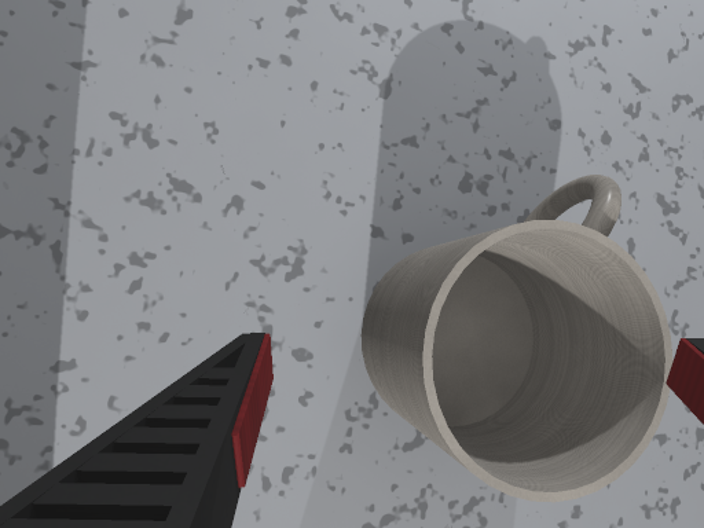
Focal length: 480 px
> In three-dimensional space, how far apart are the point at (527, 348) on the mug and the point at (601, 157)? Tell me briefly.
It's about 11.1 centimeters.
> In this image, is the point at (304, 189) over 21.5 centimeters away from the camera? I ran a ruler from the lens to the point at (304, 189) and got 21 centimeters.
no
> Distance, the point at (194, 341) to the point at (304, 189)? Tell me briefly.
It comes to 7.9 centimeters.
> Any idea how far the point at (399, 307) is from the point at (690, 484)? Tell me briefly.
I get 19.4 centimeters.
